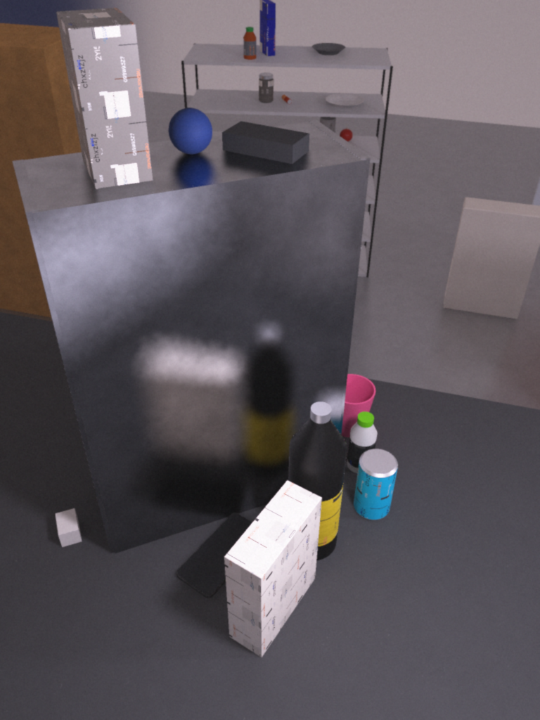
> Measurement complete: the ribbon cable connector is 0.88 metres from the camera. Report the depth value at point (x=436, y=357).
Around 2.641 metres.
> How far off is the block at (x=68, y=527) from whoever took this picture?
Around 1.101 metres.
